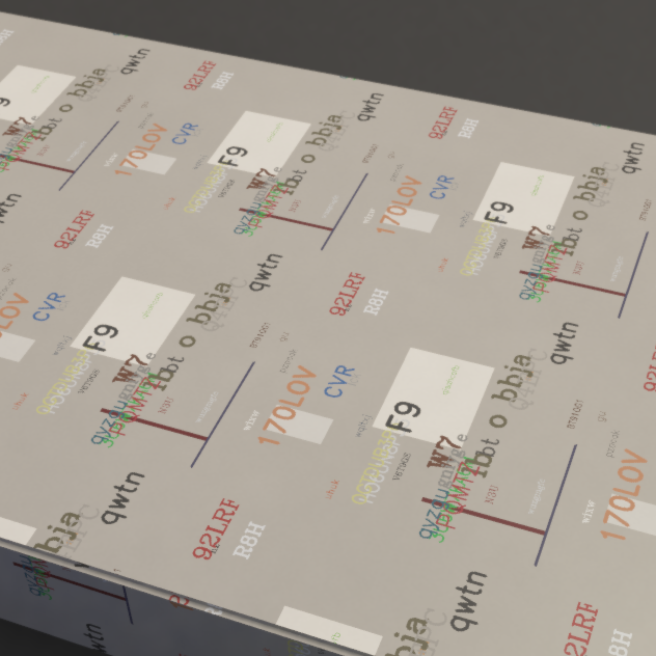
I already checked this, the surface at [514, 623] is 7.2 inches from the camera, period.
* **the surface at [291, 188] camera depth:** 9.9 inches.
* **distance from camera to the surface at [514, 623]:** 7.2 inches.
